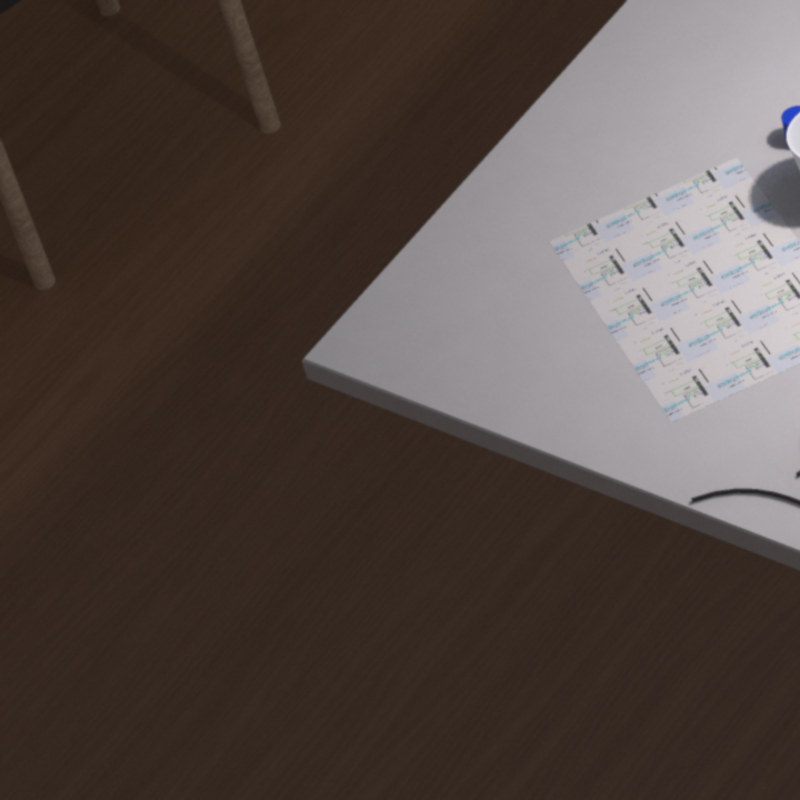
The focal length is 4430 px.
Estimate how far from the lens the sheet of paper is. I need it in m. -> around 4.33 meters
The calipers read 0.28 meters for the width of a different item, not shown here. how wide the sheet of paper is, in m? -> around 0.21 meters
